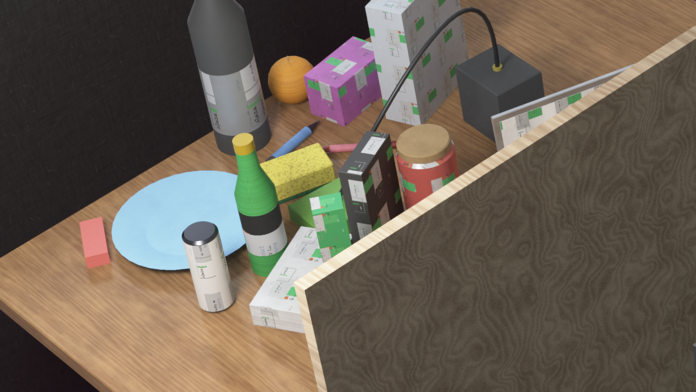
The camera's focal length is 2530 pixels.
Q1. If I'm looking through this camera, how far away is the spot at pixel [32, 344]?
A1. 4.37 m

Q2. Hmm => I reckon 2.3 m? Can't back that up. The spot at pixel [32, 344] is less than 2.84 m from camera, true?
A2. nope

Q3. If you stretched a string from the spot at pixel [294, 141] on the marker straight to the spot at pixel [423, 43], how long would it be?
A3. 0.25 m

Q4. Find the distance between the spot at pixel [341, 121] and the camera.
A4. 3.95 m

